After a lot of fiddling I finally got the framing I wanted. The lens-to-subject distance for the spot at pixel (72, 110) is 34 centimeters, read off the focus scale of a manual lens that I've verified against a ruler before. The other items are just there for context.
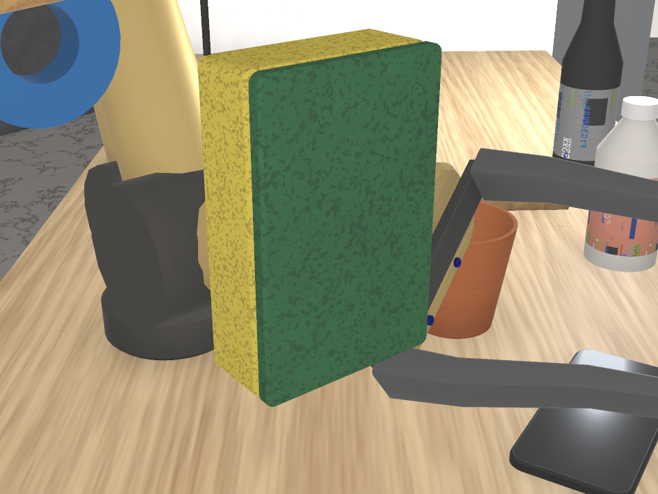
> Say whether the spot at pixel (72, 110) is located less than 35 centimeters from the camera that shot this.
Yes
